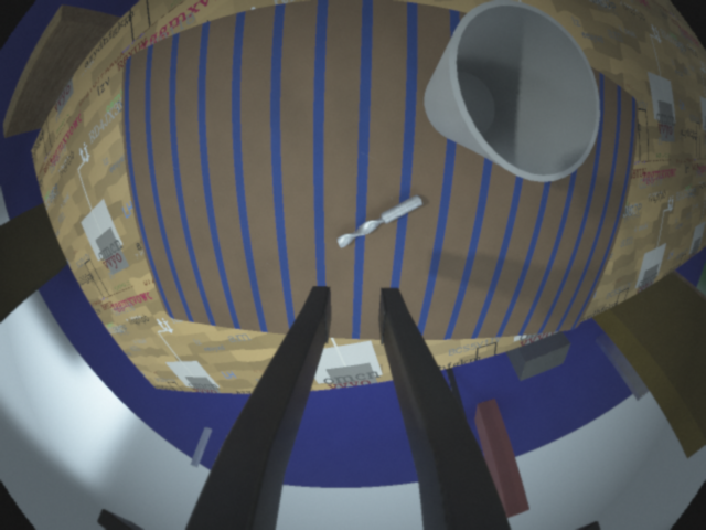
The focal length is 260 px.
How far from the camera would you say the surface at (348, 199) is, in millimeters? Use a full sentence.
Measured from the camera, the surface at (348, 199) is 197 mm away.
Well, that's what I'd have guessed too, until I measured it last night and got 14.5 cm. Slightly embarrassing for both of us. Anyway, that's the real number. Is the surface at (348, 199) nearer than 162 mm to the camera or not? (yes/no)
yes
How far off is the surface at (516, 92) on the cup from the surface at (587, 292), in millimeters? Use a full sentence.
The vector from the surface at (516, 92) on the cup to the surface at (587, 292) has a length of 196 mm.
